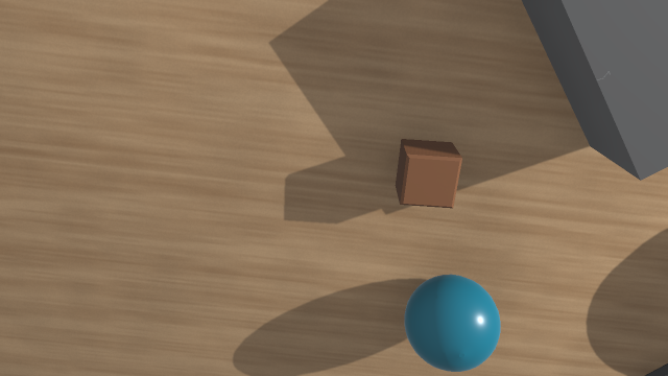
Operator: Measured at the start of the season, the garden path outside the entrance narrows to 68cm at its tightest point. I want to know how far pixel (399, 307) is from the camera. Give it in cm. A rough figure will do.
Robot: 24
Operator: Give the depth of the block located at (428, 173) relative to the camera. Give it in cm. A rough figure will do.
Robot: 19
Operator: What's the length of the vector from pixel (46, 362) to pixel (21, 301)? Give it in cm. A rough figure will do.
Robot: 4
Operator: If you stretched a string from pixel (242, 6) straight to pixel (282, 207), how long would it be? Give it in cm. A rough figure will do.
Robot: 9
